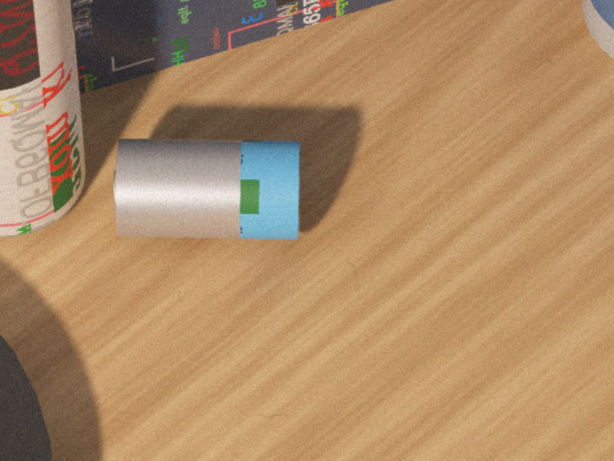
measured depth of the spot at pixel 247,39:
1135 mm.
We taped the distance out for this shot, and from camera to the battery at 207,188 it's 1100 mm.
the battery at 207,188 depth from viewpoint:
1100 mm.
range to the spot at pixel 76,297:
1111 mm.
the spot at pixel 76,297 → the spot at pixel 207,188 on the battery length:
60 mm.
